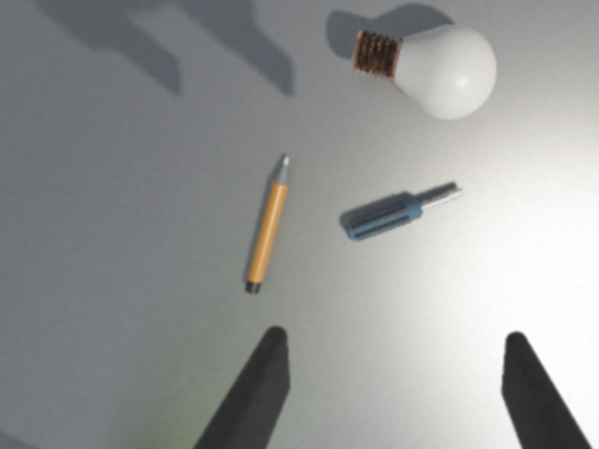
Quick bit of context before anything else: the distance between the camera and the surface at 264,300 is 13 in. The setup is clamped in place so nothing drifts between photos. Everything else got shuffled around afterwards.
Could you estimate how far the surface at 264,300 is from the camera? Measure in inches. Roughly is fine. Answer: 13
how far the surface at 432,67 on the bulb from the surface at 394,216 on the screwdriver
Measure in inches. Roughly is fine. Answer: 4
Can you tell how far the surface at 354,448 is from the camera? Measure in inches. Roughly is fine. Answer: 13
